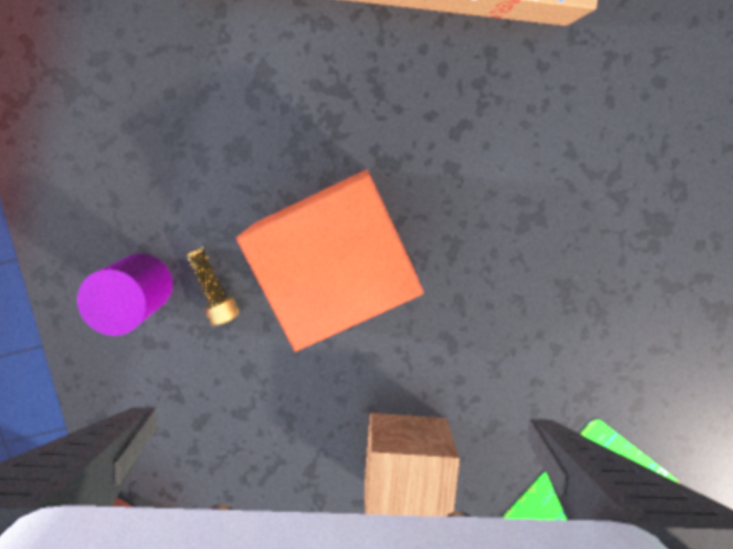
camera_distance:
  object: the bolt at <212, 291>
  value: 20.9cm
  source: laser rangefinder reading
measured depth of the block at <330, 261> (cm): 18
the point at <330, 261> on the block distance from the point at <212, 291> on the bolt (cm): 5.3
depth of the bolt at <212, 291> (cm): 20.9
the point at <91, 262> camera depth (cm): 21.4
